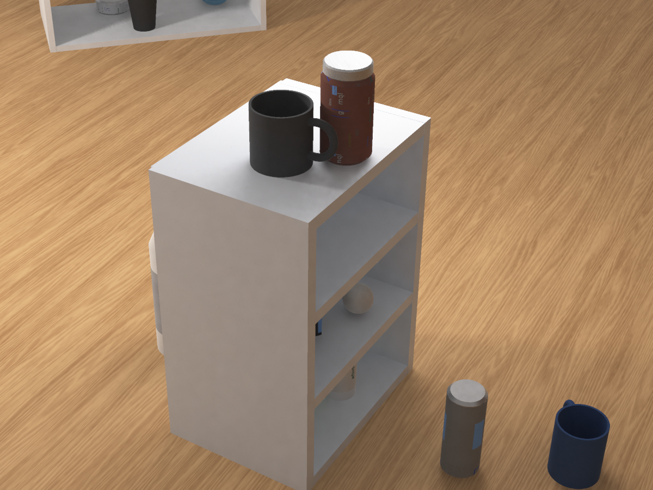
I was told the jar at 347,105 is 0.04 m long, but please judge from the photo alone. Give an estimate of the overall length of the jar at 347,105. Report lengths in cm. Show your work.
Depth ≈ 131.8 cm
Opposite edges: (345, 165), (348, 51)
Size in pixels = √((348 − 345)² + (165 − 51)²) = 114 px
Focal length ≈ 1110 px
Actual size = depth × size in pixels / focal length = 131.8 × 114 / 1110 = 13.5 cm
